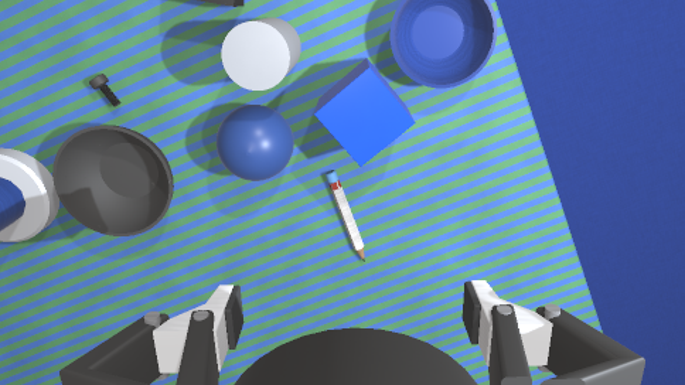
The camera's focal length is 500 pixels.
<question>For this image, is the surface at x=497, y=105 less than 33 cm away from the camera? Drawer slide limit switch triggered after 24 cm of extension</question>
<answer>no</answer>
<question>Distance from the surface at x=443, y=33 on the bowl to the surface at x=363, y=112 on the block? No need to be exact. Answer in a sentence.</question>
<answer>It's about 11 cm.</answer>
